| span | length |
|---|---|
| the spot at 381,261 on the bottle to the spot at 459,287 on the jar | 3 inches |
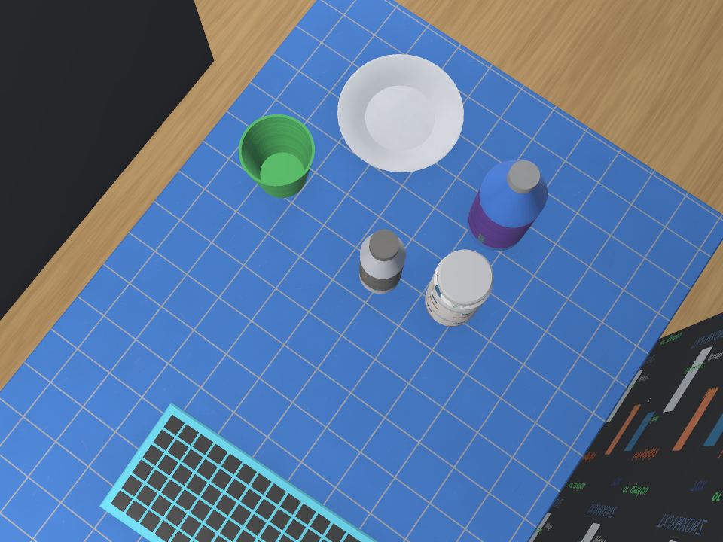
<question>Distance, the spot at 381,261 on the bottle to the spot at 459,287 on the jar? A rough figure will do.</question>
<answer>3 inches.</answer>
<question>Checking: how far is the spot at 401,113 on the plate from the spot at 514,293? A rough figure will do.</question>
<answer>Roughly 9 inches.</answer>
